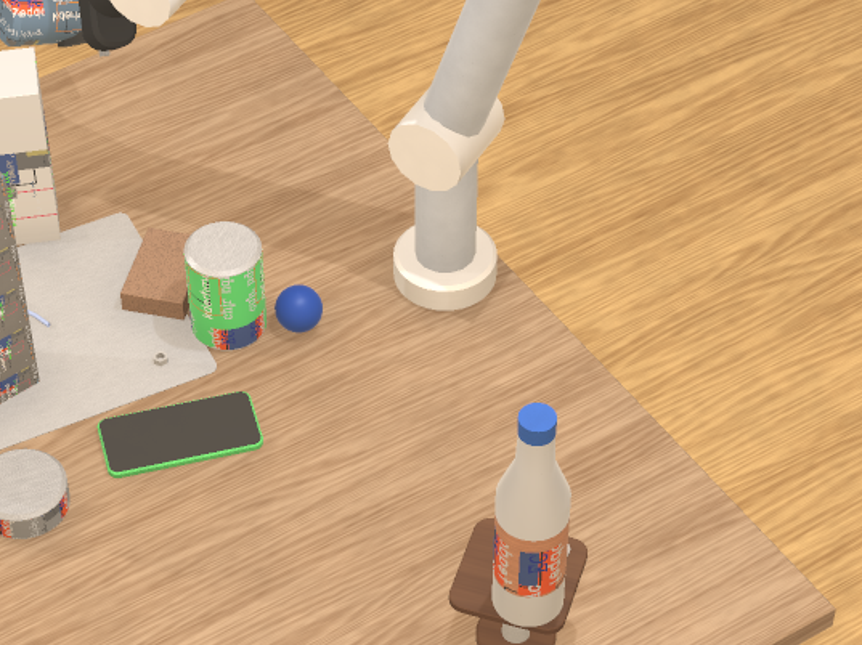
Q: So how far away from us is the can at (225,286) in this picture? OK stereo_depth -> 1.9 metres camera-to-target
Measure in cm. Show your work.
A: Depth = 190.0 cm (from the question)
No estimate is needed, so the answer is 190.0 cm.
